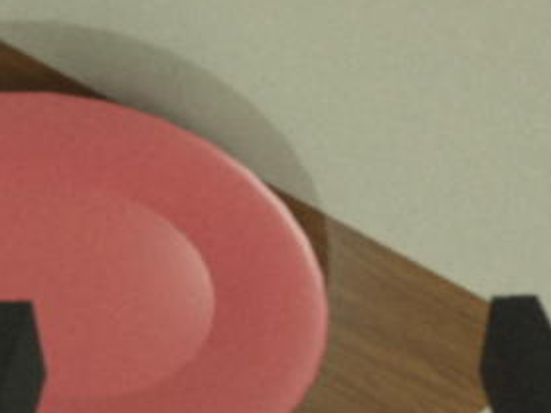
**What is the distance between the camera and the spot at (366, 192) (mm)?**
263

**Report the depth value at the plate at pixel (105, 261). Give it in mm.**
273

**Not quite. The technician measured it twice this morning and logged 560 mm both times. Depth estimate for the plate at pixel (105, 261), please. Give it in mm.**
560

